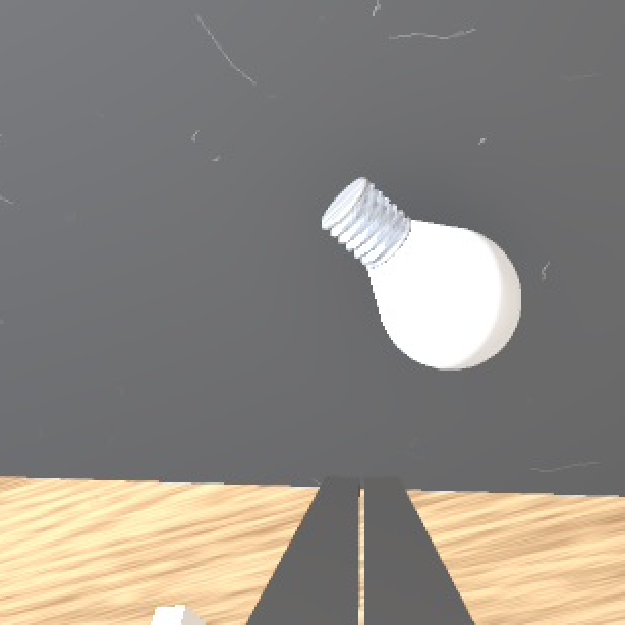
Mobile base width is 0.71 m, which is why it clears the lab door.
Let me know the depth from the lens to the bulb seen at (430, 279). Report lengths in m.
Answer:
0.17 m
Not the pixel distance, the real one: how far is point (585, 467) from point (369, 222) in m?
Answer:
0.12 m
